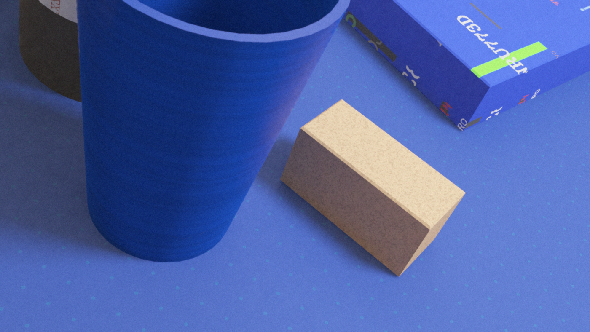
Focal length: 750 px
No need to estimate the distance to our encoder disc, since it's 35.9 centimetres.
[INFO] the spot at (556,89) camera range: 41.7 centimetres.
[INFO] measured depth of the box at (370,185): 28.2 centimetres.
